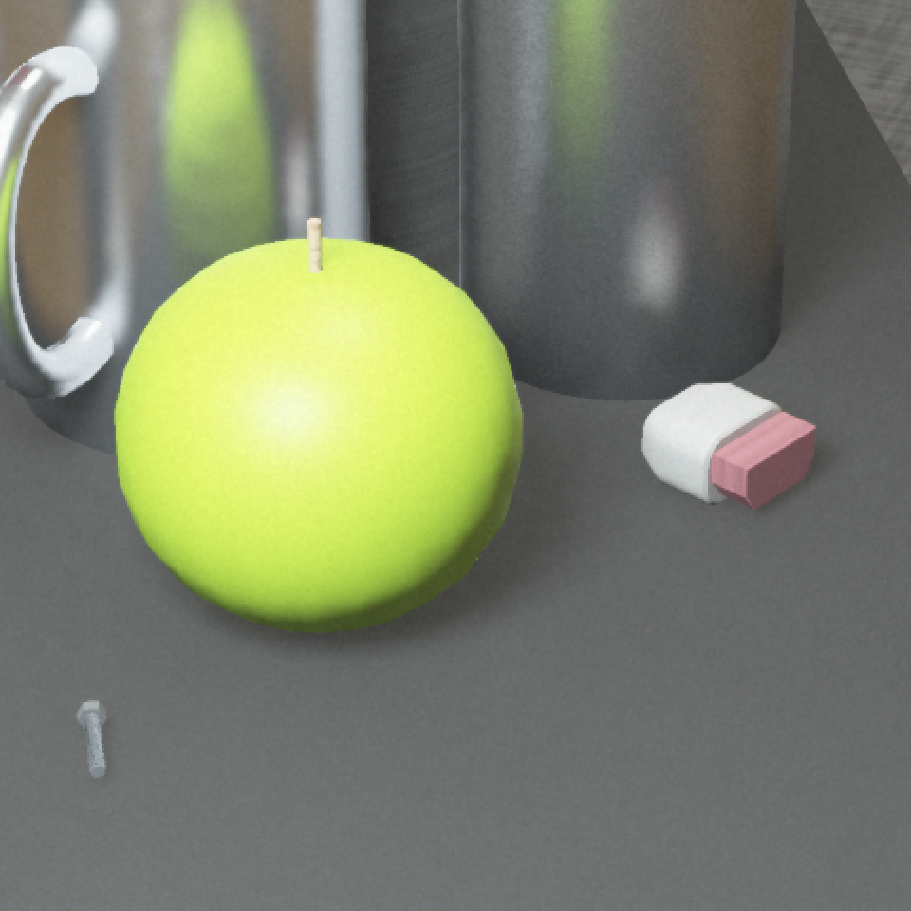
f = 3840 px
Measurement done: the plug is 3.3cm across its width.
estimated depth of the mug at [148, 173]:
75cm
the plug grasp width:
3.3cm
